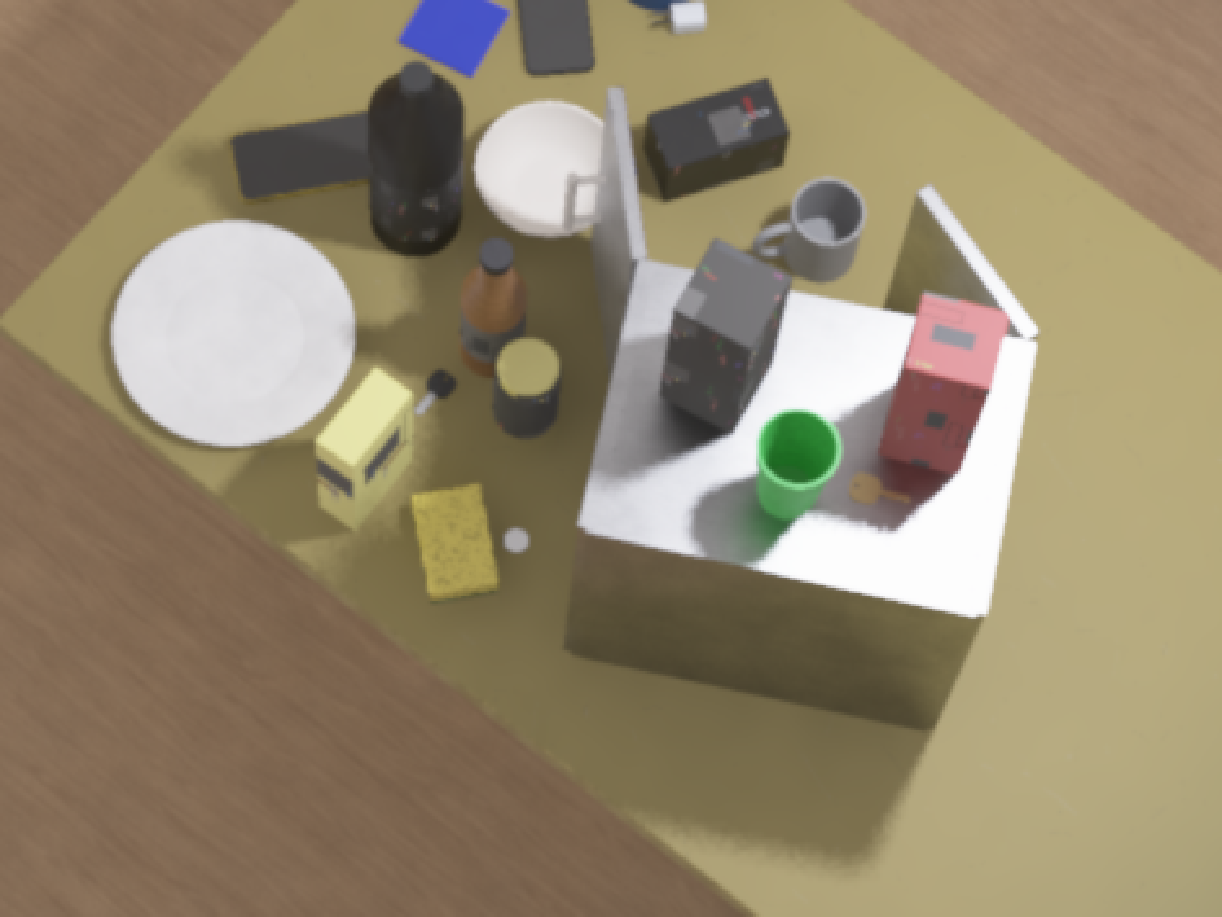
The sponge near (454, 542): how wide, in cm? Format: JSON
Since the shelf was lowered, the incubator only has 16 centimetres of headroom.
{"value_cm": 7}
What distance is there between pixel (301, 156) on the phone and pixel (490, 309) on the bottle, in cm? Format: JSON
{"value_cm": 32}
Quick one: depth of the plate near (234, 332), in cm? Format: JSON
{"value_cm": 375}
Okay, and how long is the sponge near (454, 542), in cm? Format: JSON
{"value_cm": 10}
